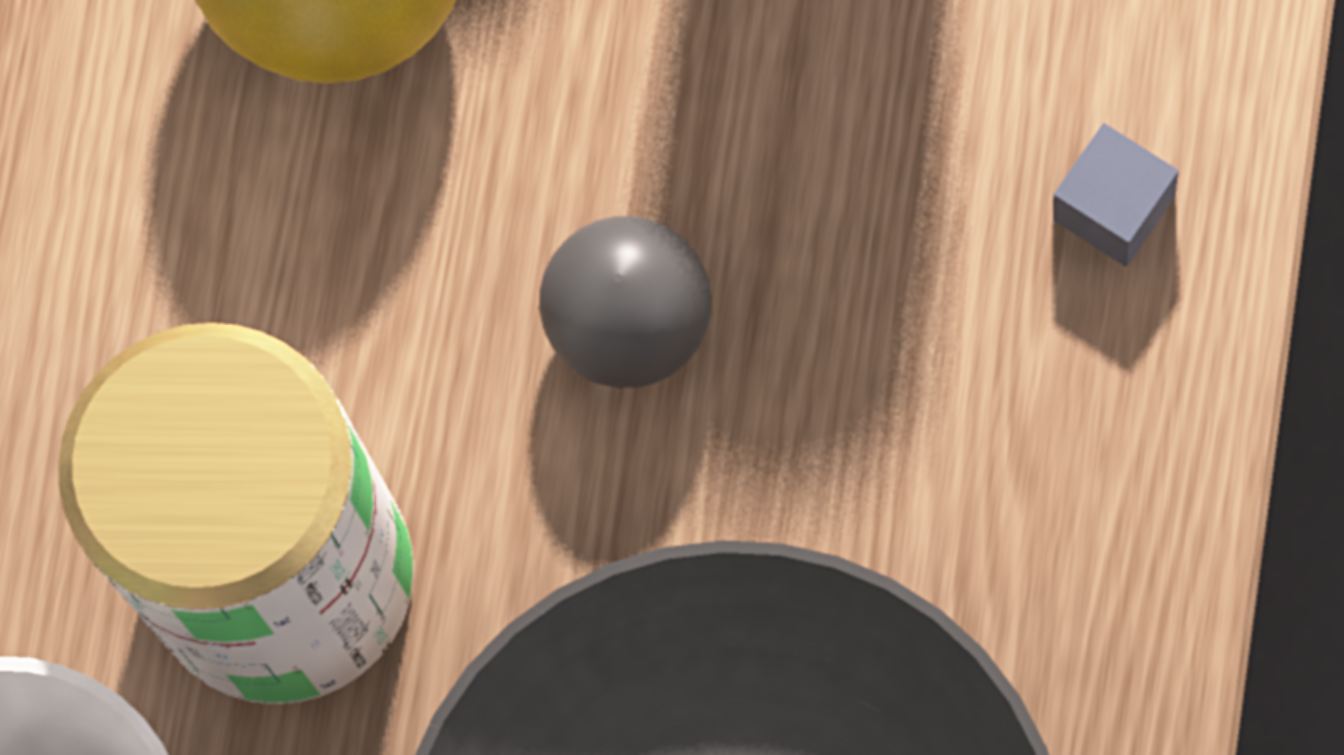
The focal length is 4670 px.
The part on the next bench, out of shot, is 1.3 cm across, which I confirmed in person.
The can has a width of 6 cm.
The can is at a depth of 104 cm.
